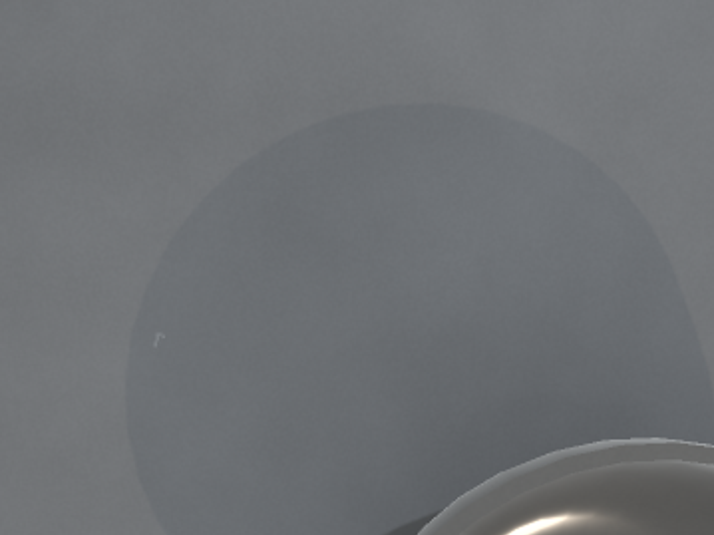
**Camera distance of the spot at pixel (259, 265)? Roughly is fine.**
20 centimetres

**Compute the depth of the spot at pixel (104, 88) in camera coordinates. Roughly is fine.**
20 centimetres

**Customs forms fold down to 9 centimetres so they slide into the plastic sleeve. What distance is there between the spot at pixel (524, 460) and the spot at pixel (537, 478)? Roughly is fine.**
4 centimetres

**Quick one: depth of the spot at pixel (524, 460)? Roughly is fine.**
22 centimetres

